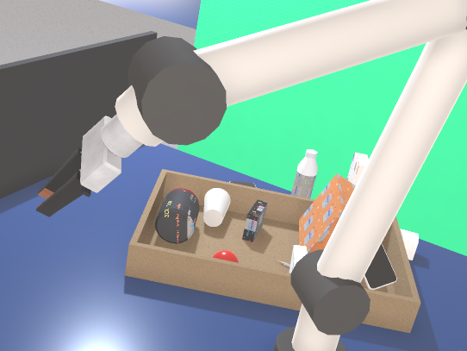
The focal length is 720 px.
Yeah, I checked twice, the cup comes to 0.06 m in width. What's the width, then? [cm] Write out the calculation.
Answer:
Real size ≈ 6.0 cm, as given
There's nothing to calculate: the width is 6.0 cm.
